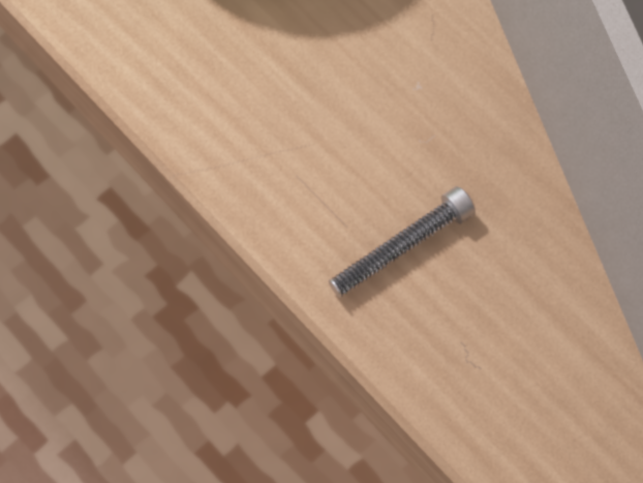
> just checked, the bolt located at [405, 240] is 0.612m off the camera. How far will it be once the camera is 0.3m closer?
Going by the figure you gave, it's 0.312m.
